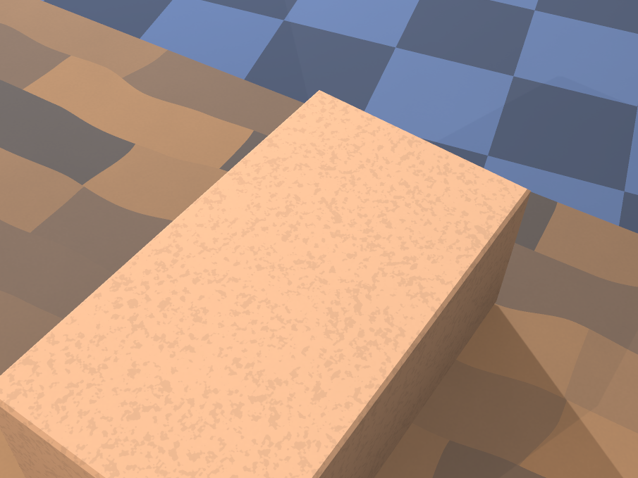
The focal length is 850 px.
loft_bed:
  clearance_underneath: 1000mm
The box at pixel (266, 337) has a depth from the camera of 163mm.
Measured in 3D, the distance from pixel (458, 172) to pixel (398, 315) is 44mm.
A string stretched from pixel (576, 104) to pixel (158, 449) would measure 192mm.
